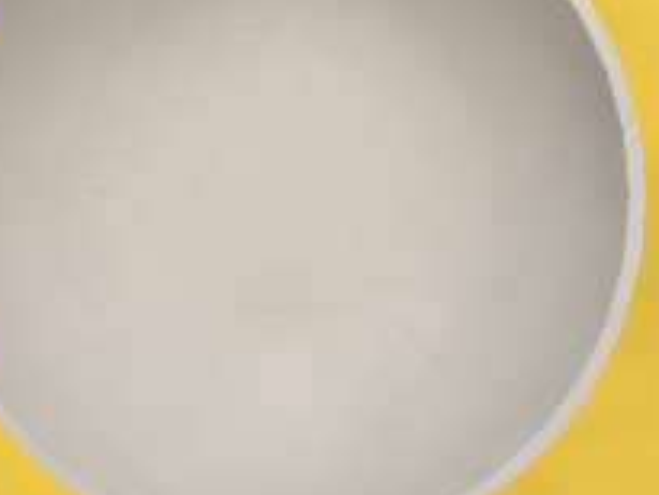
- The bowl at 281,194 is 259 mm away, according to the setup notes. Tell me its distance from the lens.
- 259 mm.
